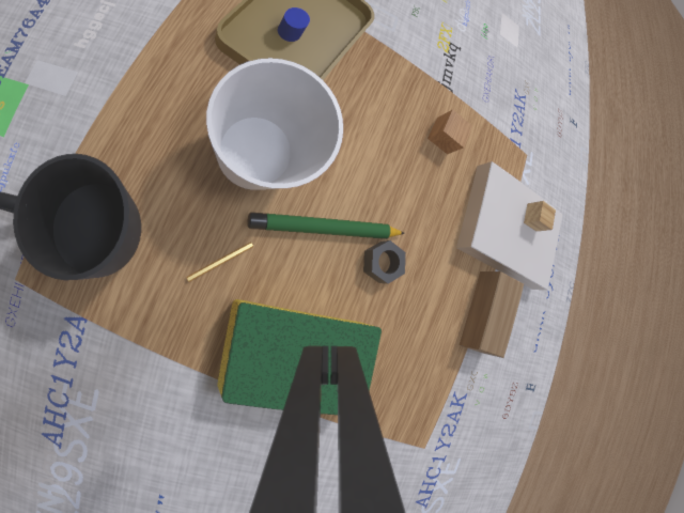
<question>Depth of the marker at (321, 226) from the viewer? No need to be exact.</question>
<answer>~0.32m</answer>
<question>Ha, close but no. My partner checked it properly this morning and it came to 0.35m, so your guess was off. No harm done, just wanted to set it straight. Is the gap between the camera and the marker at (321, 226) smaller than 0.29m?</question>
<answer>nope</answer>
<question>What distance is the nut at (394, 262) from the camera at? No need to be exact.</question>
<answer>~0.38m</answer>
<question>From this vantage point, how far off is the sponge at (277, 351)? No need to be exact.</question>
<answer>~0.3m</answer>
